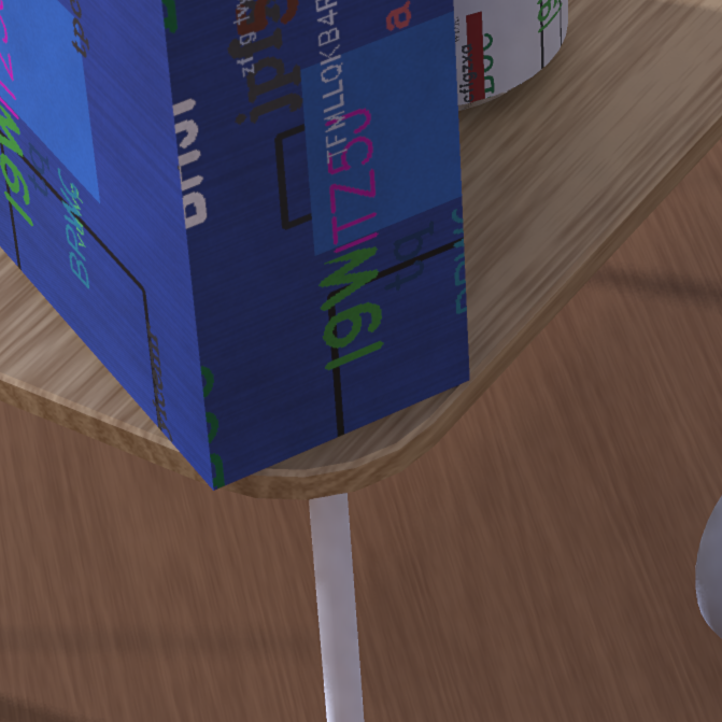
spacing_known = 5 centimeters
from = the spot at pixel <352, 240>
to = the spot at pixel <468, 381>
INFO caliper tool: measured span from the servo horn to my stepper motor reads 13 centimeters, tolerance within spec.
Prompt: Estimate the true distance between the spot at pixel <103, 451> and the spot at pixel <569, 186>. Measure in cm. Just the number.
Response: 19.5

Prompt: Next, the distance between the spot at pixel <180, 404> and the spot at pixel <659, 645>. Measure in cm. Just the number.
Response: 19.8

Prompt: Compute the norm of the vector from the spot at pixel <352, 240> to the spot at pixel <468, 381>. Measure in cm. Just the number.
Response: 5

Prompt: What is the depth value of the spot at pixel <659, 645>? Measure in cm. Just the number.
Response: 81.3

